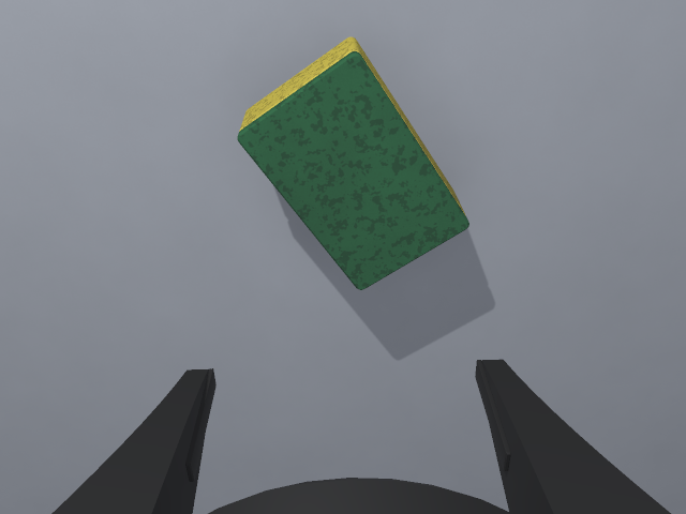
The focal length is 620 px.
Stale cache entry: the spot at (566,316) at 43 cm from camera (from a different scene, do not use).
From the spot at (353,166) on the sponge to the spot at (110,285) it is 17 cm.
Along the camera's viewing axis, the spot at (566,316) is 39 cm out.
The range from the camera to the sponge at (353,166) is 29.3 cm.
